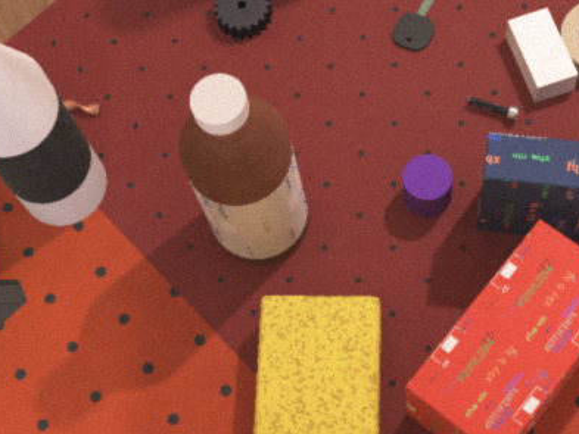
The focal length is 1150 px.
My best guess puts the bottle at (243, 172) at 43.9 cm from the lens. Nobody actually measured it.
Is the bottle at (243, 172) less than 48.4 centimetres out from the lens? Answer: No
